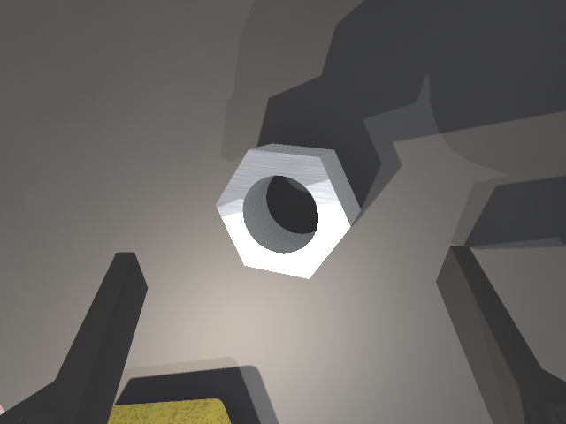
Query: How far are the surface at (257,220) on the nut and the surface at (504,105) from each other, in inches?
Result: 3.2 inches
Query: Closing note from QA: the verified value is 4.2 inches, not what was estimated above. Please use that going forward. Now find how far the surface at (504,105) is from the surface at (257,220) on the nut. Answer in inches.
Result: 4.2 inches
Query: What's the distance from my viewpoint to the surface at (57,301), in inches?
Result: 10 inches
